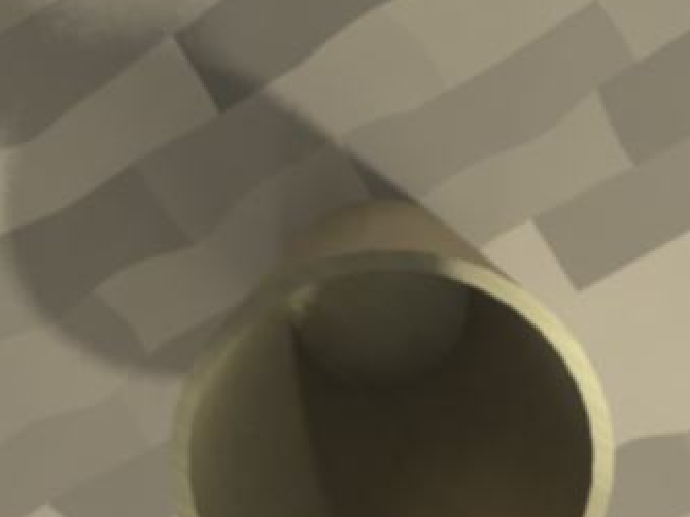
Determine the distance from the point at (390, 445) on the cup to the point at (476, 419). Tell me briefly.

They're about 21 millimetres apart.

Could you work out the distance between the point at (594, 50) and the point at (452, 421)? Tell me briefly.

That's roughly 90 millimetres.

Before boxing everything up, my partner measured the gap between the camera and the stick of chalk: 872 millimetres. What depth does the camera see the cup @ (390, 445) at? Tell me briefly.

Close to 247 millimetres.

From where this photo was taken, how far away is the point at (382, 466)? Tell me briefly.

239 millimetres.

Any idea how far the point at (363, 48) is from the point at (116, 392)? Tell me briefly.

I'd say 103 millimetres.

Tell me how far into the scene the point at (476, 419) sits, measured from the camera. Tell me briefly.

Depth: 238 millimetres.

